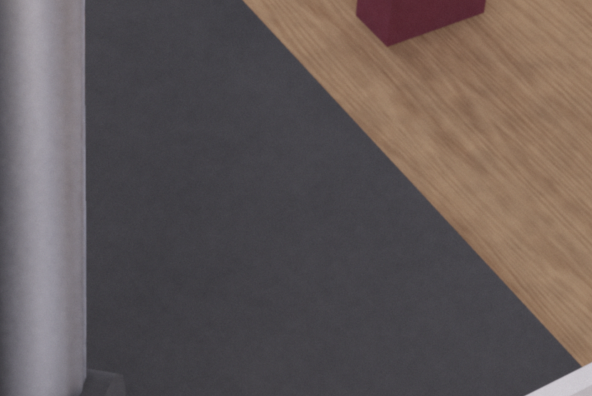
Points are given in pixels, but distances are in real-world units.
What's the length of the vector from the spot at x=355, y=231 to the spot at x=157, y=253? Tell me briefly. roughly 14.9 centimeters
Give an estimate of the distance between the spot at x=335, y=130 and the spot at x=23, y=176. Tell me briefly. Somewhere around 59.6 centimeters.
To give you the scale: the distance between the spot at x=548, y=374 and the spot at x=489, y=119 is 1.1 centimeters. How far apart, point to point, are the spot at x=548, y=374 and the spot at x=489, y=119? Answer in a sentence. About 152.5 centimeters, going by the photo. Is 1.1 centimeters a typo?
